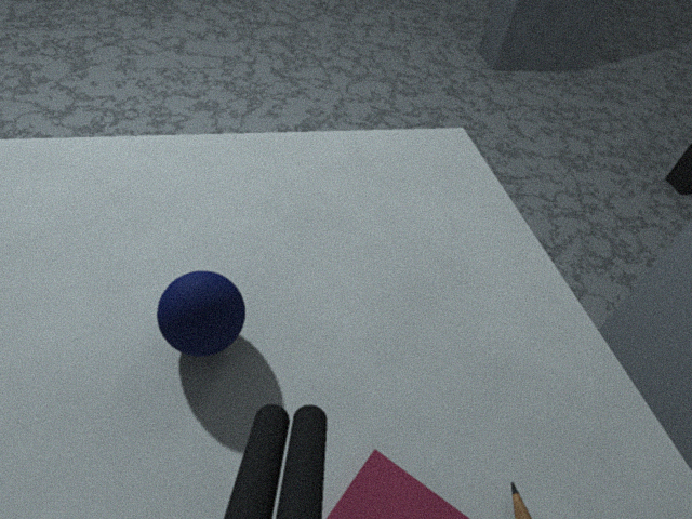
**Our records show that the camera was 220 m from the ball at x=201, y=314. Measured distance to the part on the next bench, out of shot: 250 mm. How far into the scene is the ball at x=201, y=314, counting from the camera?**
That 220 m doesn't fit this picture. I'd estimate 222 mm.

